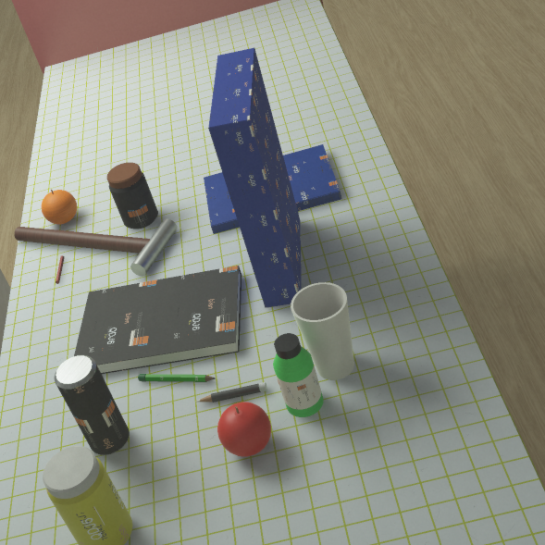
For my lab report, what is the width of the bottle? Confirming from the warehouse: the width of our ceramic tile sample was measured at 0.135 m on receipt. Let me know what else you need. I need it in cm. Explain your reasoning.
Distance from the camera: about 107.9 cm
Edges: (277, 380), (314, 369)
Apparent size = sqrt((314 - 277)^2 + (380 - 369)^2) = 39 px
Focal length: about 910 px
Physical size = distance from the camera * apparent size / focal length = 107.9 * 39 / 910 = 4.6 cm
